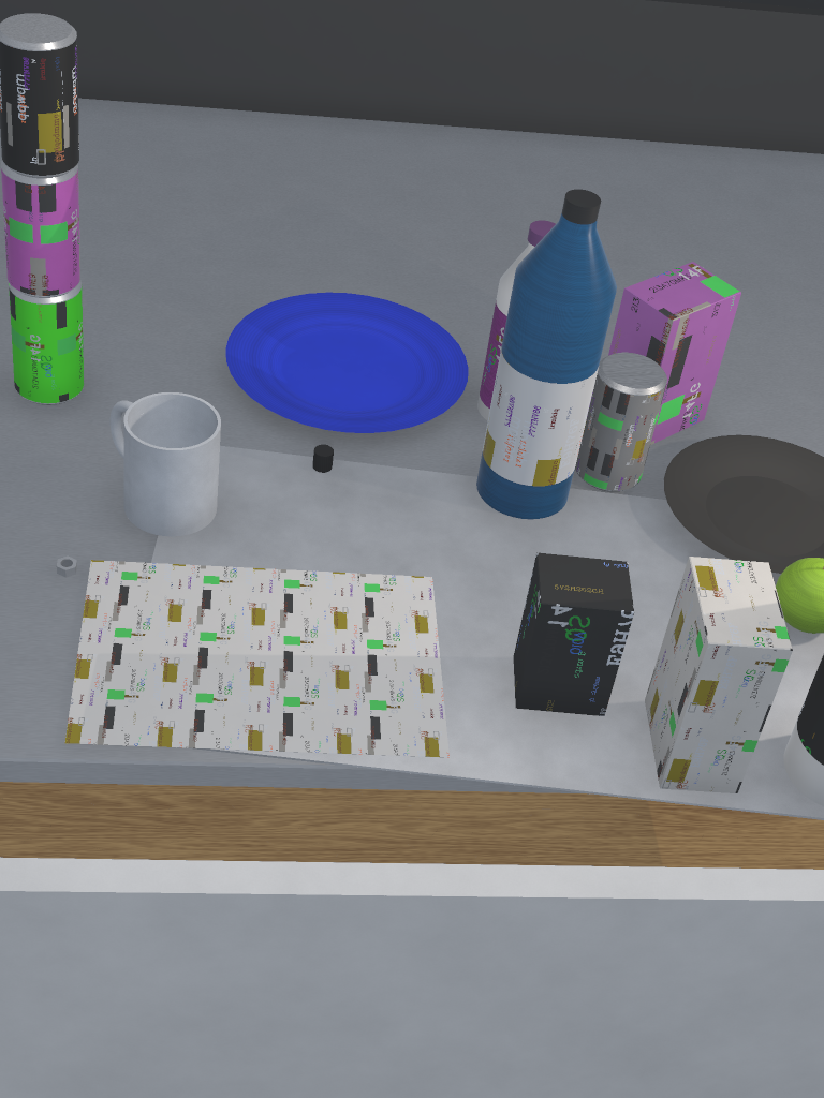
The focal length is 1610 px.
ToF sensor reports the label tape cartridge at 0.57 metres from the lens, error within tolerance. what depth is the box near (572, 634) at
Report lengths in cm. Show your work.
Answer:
Physical size ≈ 8.7 cm
Edges: (520, 623), (623, 646)
Size in the image = √((623 − 520)² + (646 − 623)²) = 106 px
Distance from the camera = focal length × physical size / size in the image = 1610 × 8.7 / 106 = 132.1 cm
